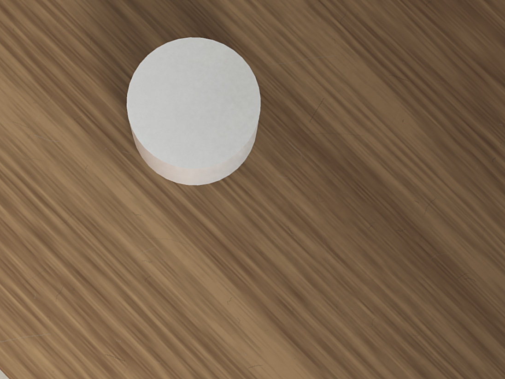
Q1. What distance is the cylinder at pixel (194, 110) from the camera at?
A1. That's 24 inches.

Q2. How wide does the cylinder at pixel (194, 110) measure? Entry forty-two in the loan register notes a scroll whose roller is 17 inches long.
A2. My estimate is 2.1 inches.

